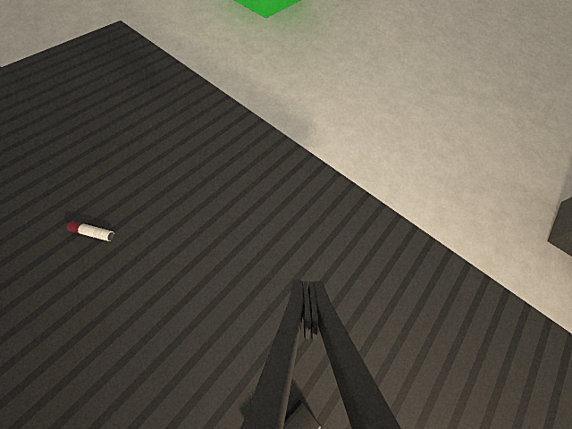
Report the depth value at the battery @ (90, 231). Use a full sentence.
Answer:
The camera sees the battery @ (90, 231) at a depth of 0.268 metres.
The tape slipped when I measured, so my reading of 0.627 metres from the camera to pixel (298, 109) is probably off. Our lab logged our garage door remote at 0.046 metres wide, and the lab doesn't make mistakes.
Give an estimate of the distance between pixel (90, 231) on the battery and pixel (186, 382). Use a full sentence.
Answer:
Measured in 3D, the distance from pixel (90, 231) on the battery to pixel (186, 382) is 0.175 metres.
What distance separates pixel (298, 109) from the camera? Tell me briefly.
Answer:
The distance from the camera to pixel (298, 109) is 1.409 metres.
